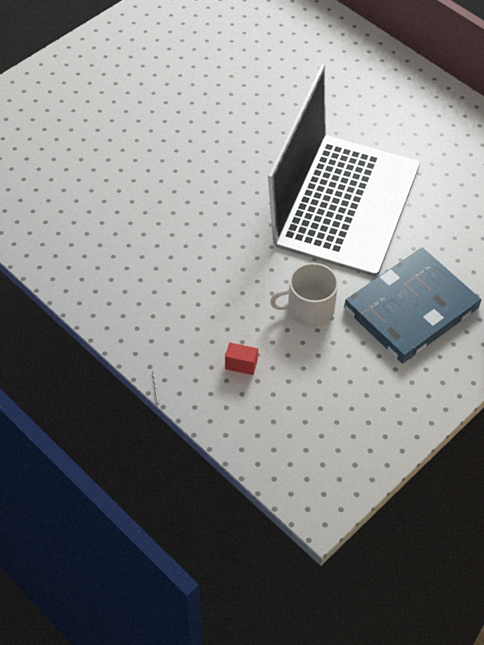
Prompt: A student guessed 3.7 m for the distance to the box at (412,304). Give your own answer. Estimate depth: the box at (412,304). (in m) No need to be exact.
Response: Around 2.1 m.

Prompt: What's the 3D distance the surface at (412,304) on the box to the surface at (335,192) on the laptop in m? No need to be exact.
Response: Around 0.3 m.

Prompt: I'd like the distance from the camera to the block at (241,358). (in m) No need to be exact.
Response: Around 2 m.

